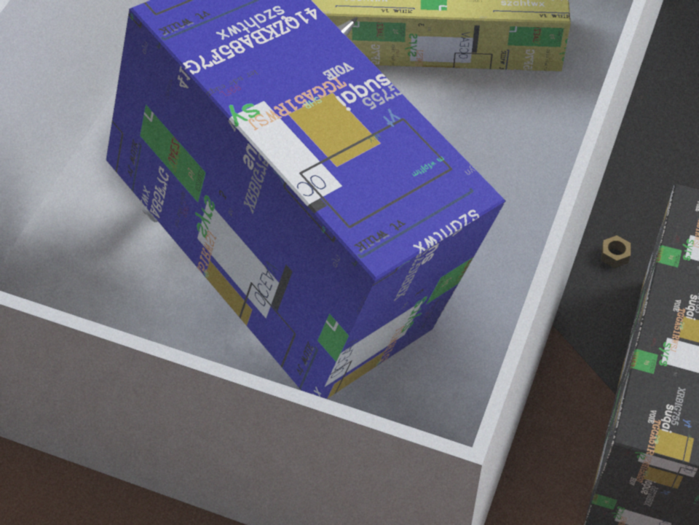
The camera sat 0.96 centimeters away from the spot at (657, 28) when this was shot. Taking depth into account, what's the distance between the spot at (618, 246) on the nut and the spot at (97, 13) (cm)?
About 27.9 centimeters.
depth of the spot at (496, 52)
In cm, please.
About 68.1 centimeters.
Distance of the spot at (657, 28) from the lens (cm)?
That 0.96 centimeters doesn't fit this picture. I'd estimate 71.4 centimeters.
